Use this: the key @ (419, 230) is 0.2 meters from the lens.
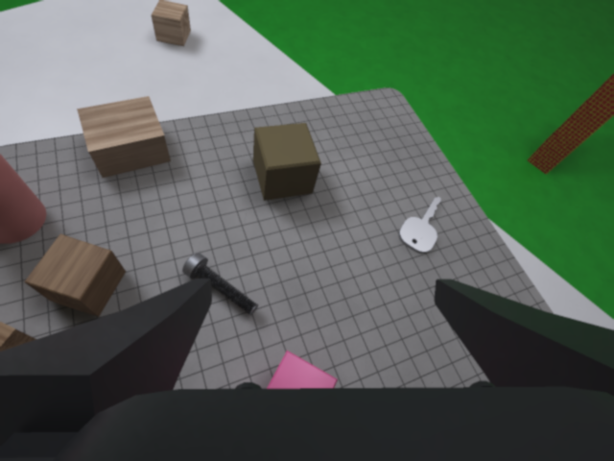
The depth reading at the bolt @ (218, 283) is 0.16 meters.
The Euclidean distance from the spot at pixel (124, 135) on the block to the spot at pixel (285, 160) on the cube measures 0.08 meters.
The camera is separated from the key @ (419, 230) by 0.2 meters.
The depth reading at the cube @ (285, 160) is 0.18 meters.
